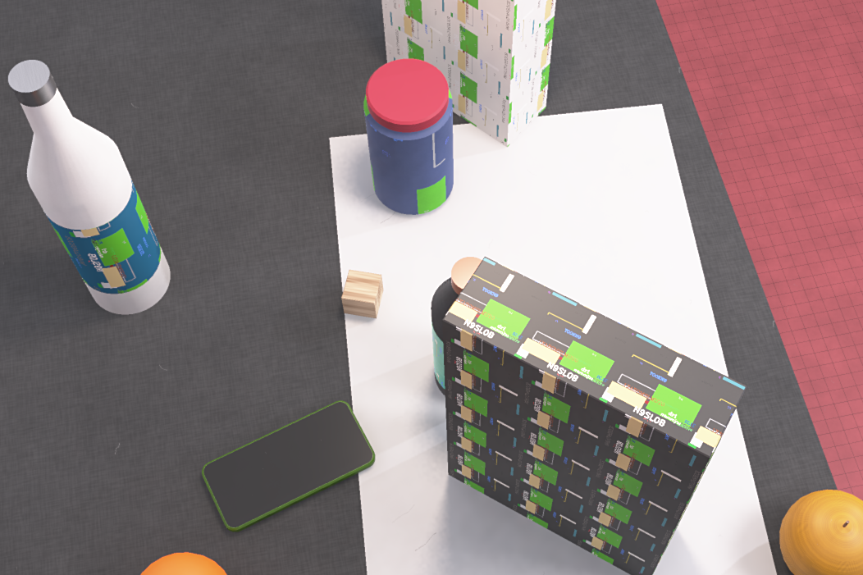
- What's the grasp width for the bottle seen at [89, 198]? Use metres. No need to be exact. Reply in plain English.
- roughly 0.07 metres
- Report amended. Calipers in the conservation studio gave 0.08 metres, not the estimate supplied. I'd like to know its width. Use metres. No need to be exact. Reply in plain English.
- I'll go with the given 0.08 metres.
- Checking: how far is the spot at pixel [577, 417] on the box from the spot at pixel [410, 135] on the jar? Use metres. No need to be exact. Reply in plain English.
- Straight line: 0.4 metres.
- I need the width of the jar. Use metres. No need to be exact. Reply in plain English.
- 0.08 metres wide.
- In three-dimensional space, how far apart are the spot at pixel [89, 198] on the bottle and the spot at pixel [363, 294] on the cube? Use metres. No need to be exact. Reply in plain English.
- It comes to 0.28 metres.
